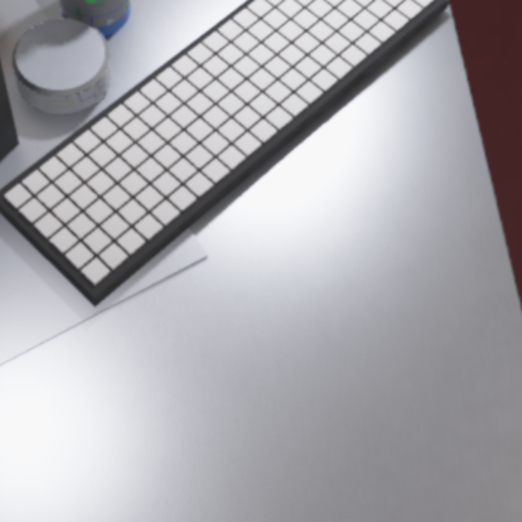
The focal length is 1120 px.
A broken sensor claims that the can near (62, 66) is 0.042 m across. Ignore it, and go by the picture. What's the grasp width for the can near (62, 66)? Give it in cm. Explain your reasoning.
Distance ≈ 96.2 cm
Opposite edges: (16, 75), (109, 56)
Apparent size = sqrt((109 - 16)^2 + (75 - 56)^2) = 95 px
Physical size = distance * apparent size / focal length = 96.2 * 95 / 1120 = 8.2 cm
